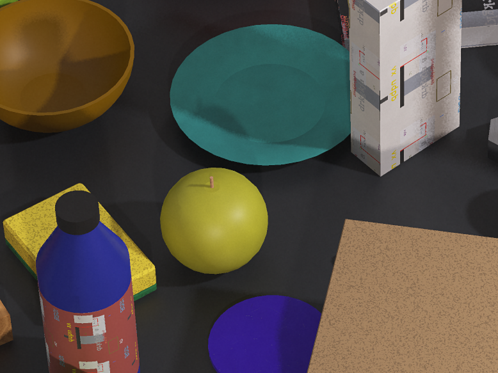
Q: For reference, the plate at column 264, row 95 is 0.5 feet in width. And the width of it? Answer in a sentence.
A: The true width of the plate at column 264, row 95 is 0.5 feet.
